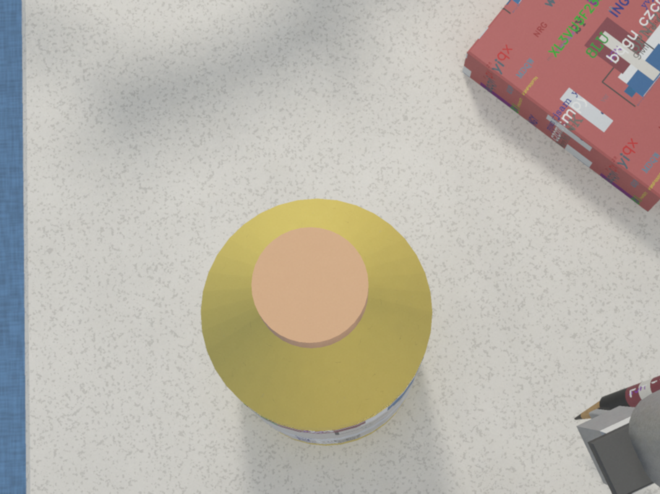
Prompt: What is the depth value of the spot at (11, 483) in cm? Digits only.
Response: 134.9

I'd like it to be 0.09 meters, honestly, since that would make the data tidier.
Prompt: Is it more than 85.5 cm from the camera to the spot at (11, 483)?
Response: yep

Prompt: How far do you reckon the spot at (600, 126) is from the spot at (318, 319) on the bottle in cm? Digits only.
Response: 20

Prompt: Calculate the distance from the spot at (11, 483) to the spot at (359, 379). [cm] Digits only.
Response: 99.9

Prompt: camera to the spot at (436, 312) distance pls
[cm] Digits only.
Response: 55.5

